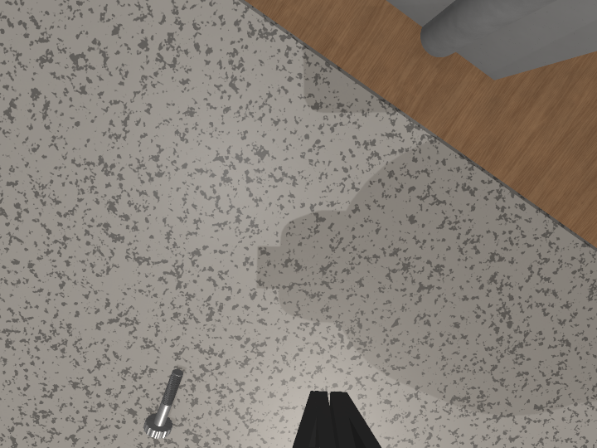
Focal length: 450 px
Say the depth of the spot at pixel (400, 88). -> about 97.2 cm
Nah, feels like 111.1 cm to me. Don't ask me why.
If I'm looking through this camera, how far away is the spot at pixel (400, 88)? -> about 97.2 cm
